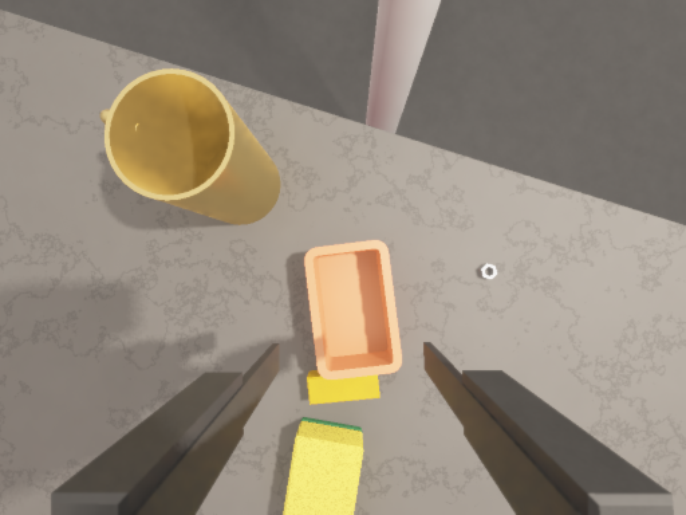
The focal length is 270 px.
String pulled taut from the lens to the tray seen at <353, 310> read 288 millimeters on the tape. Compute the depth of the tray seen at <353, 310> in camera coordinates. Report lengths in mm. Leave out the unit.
288

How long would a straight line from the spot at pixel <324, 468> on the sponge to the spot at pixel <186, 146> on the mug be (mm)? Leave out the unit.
328

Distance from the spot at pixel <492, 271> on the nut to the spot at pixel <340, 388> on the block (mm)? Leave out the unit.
196

